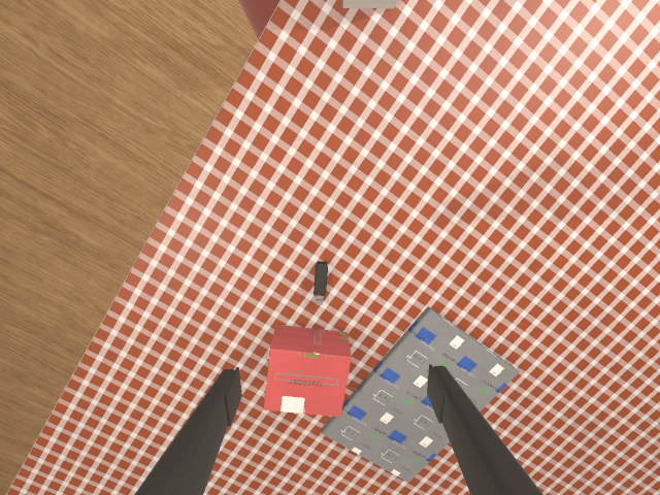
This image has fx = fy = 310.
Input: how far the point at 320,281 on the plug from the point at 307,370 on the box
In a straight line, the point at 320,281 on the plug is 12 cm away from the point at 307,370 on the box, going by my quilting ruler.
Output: 12 cm
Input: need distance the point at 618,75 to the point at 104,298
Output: 178.2 cm
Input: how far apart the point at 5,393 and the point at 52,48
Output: 160.6 cm
